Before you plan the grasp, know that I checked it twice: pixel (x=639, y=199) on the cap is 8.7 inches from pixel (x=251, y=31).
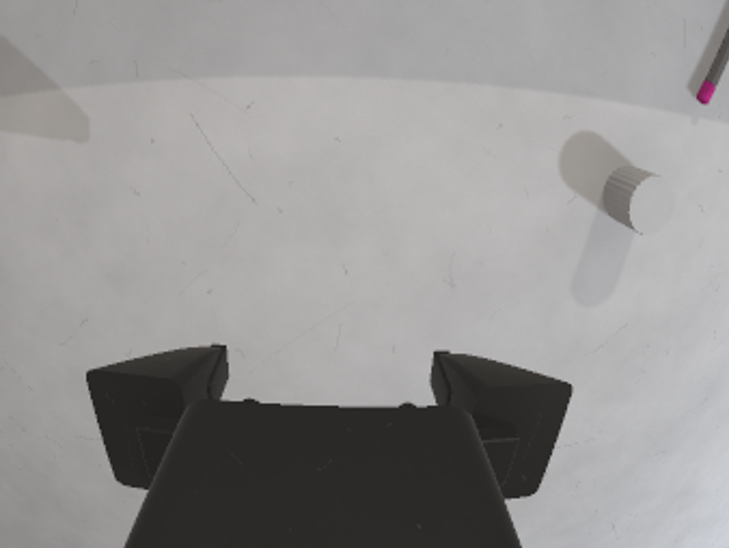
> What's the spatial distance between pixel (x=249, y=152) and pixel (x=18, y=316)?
About 7.9 inches
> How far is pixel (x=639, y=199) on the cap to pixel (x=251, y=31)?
8.7 inches
